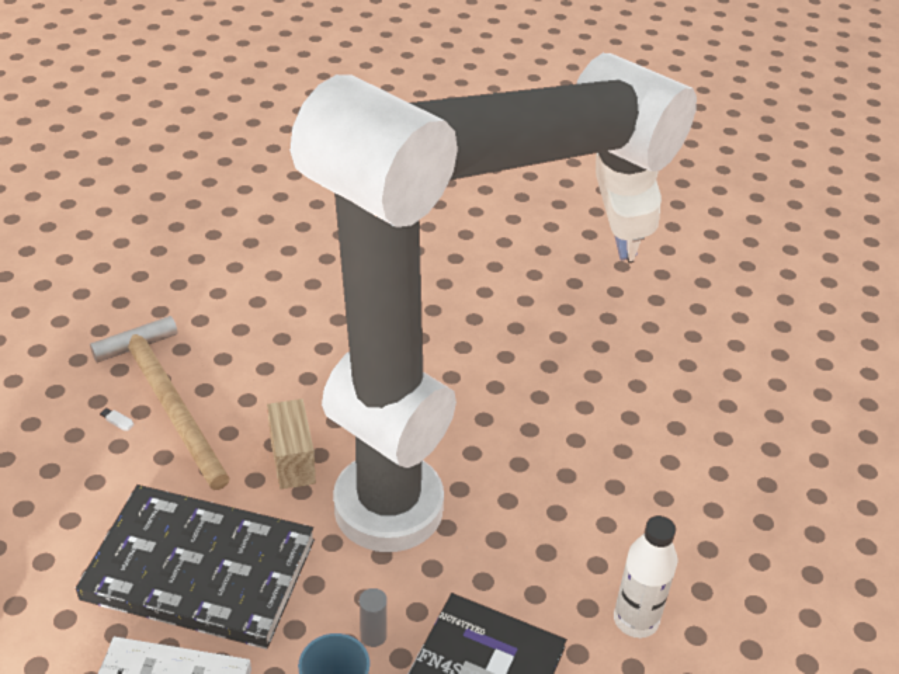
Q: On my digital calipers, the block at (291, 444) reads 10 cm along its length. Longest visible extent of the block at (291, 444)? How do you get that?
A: True span ≈ 10.0 cm (as stated)
Answer: 10.0 cm
